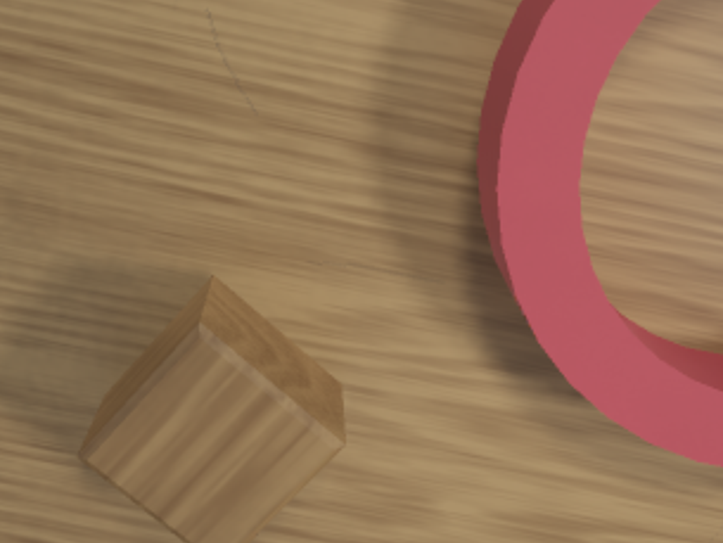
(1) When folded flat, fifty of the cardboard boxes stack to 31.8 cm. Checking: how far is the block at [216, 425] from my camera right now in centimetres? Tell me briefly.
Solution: It's 18.9 cm away.
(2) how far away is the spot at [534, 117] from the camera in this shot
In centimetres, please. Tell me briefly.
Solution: Approximately 18.5 cm.
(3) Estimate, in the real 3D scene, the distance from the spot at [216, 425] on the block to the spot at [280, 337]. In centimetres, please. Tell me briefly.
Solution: Around 2.9 cm, point to point.
